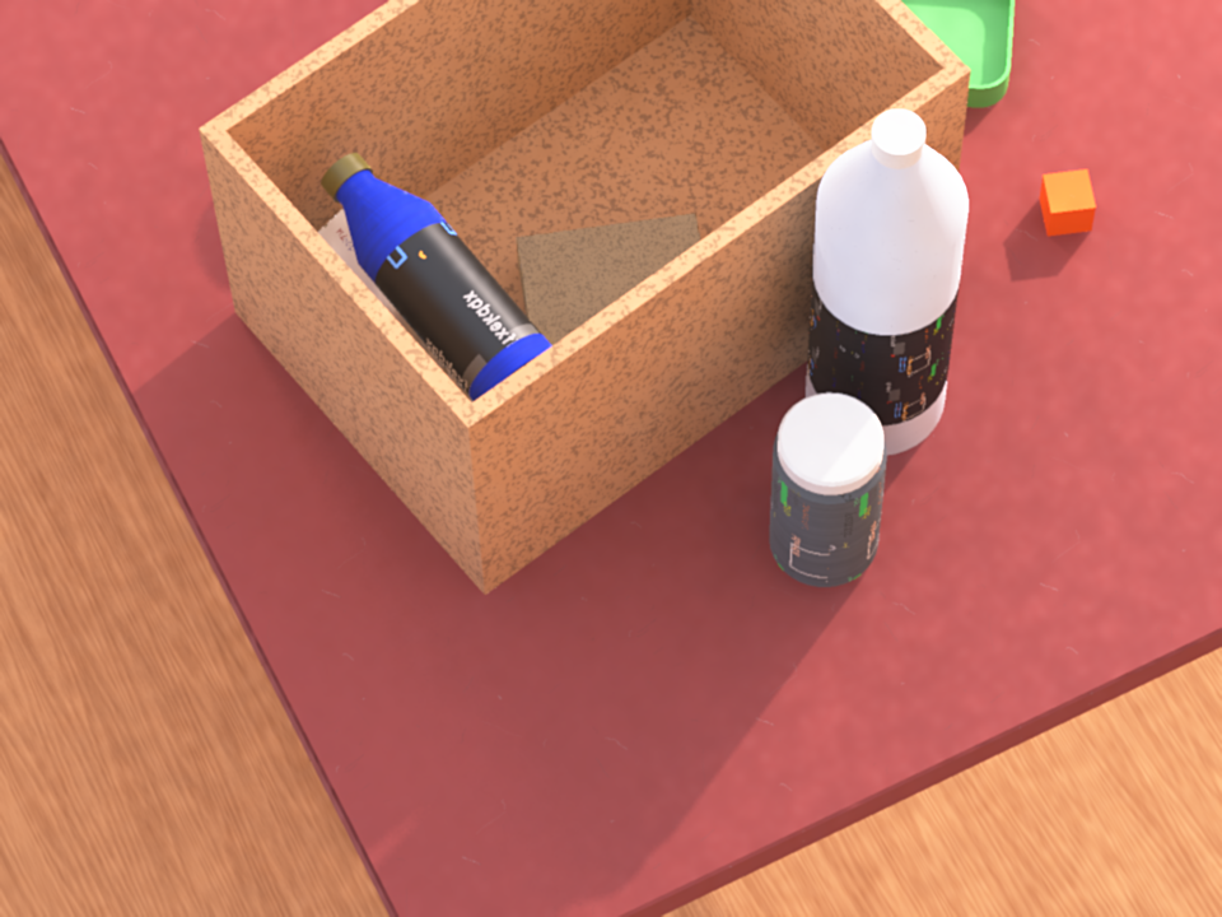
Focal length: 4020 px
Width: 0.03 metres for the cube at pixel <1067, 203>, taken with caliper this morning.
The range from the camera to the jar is 2.11 metres.
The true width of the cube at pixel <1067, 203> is 0.03 metres.
